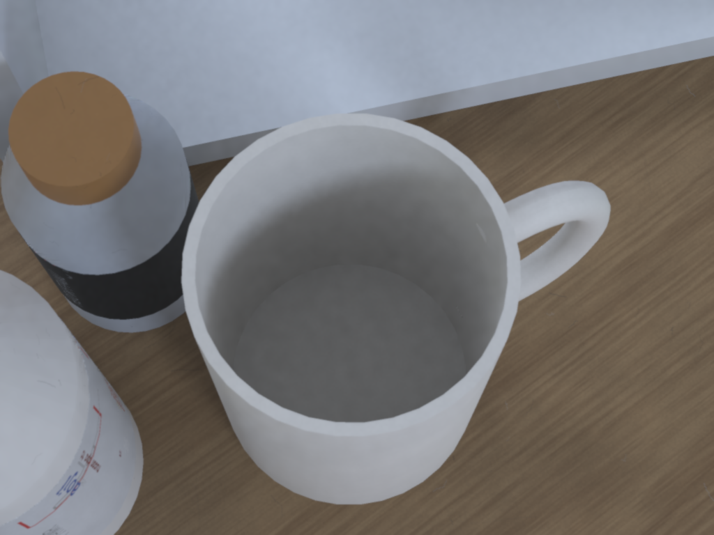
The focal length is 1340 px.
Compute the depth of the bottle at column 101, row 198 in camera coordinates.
33 centimetres

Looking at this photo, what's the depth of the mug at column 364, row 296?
41 centimetres

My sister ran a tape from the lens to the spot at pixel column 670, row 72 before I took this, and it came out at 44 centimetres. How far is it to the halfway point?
22 centimetres

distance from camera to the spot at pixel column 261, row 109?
42 centimetres

